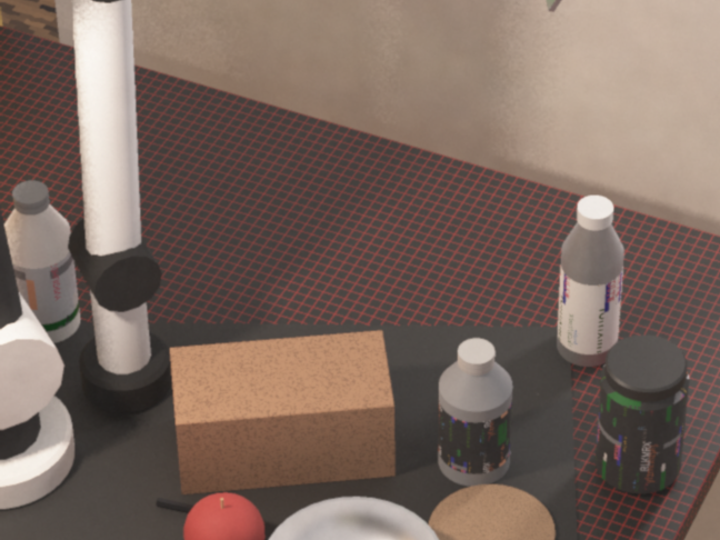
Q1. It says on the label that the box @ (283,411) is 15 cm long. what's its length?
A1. 15 cm.

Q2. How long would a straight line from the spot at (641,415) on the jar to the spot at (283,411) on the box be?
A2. 24 cm.

